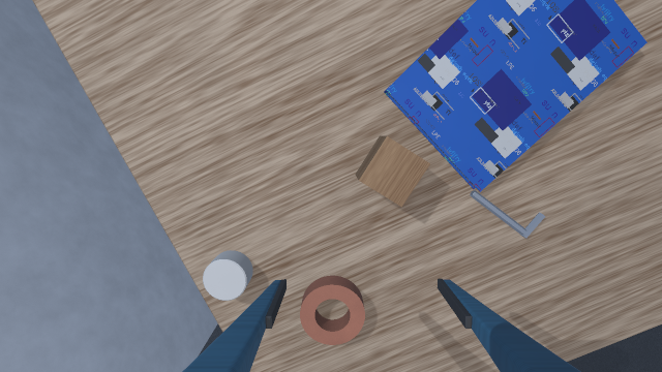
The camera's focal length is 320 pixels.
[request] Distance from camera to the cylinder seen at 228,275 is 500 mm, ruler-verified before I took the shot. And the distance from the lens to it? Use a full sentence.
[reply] The camera sees the cylinder seen at 228,275 at a depth of 500 mm.
